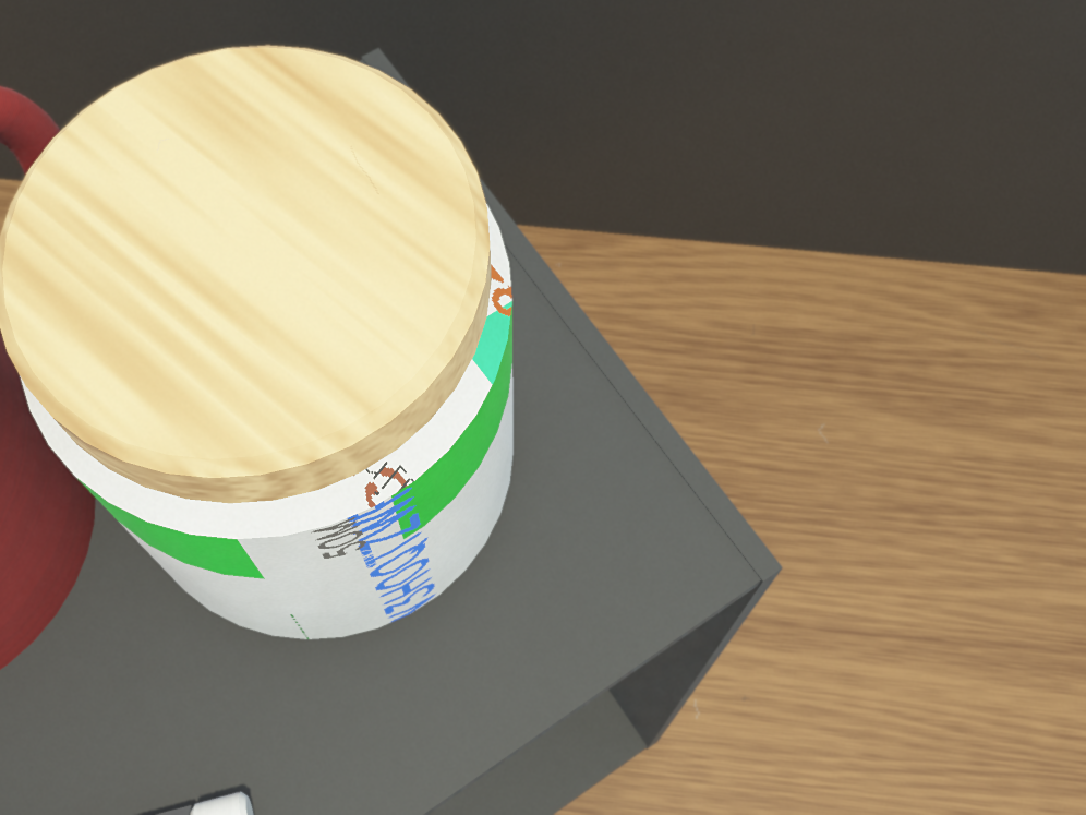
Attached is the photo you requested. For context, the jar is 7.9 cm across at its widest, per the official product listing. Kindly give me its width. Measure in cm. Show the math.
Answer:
Actual size ≈ 7.9 cm (from the question)
There's nothing to calculate: the width is 7.9 cm.
